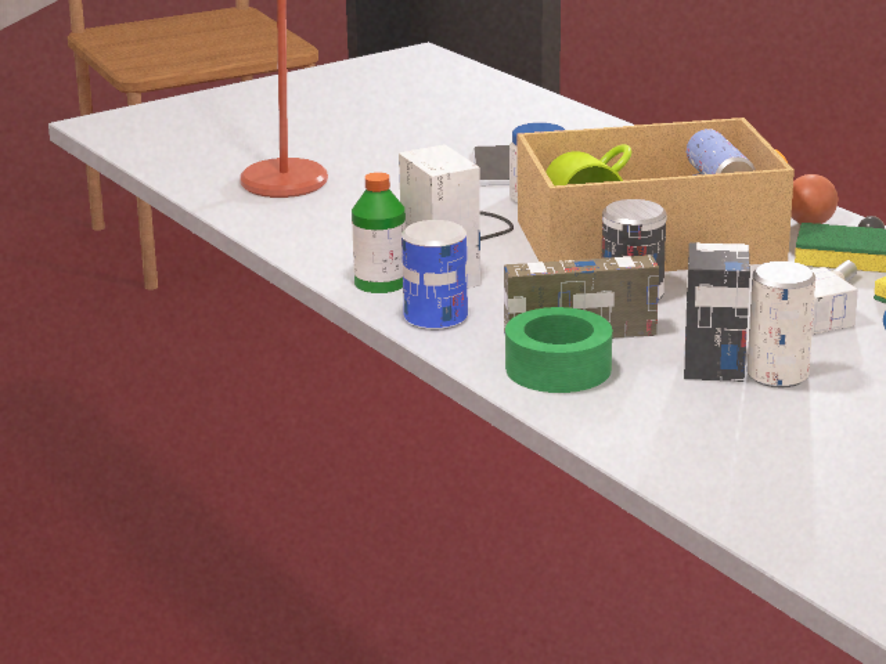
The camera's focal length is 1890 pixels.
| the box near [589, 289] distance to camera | 211 cm |
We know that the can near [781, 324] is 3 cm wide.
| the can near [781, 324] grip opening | 3 cm |
